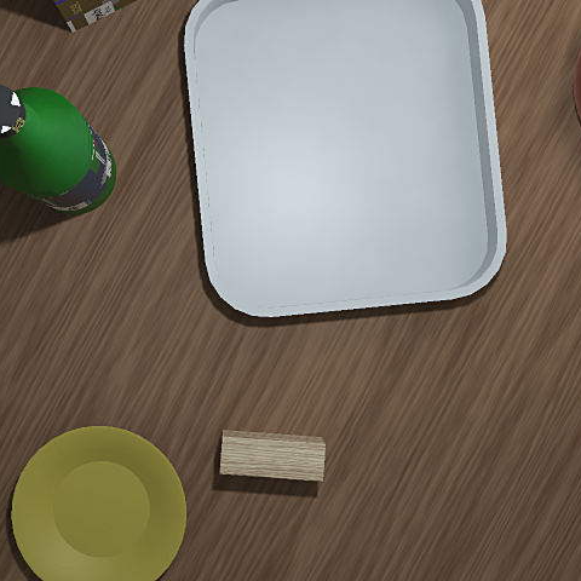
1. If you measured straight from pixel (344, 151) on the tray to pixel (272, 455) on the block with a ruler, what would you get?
My estimate is 28 centimetres.
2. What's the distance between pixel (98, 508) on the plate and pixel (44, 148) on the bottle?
About 36.8 centimetres, straight-line.
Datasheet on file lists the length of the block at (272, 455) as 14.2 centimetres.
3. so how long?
The answer is 14.2 centimetres.
